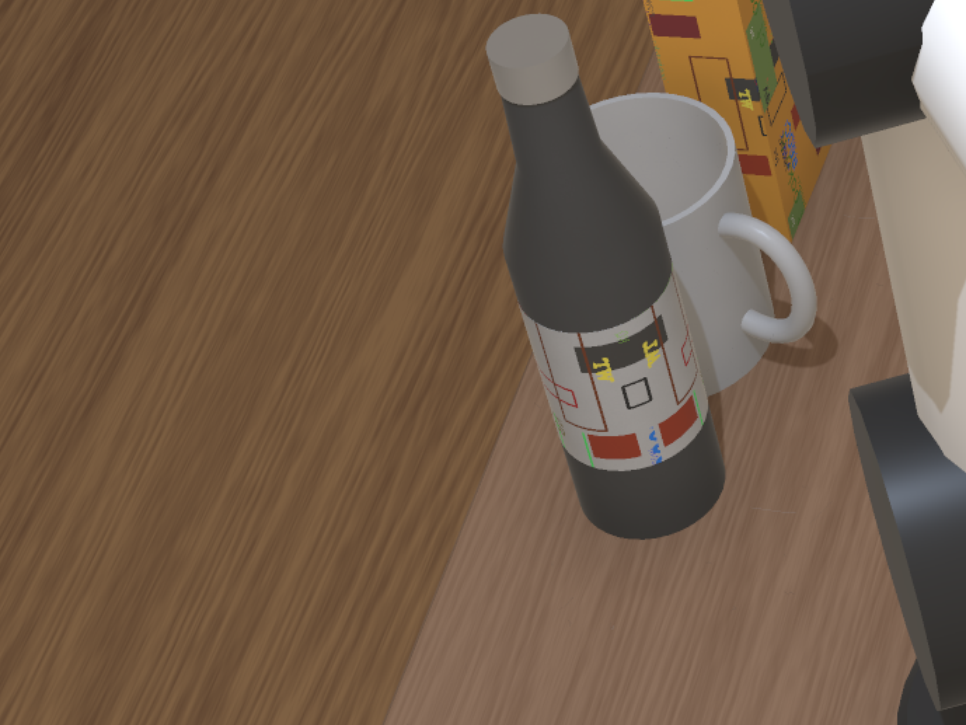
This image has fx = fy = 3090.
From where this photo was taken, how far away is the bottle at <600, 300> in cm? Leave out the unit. 113.3
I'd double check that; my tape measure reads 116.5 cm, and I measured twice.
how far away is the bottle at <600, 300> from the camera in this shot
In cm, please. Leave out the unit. 116.5
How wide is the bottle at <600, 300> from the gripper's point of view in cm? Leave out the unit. 6
